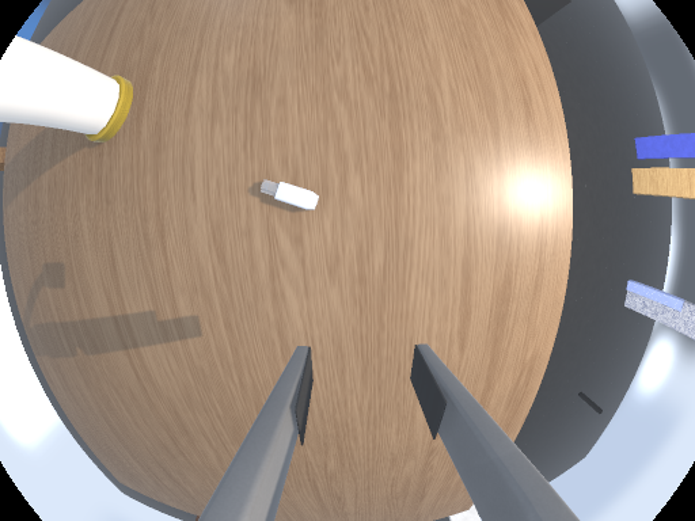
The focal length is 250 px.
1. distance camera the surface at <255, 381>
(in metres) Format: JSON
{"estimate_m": 0.254}
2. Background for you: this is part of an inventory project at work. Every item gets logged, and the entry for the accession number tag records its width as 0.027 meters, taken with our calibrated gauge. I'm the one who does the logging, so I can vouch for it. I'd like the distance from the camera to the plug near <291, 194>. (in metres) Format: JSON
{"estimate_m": 0.204}
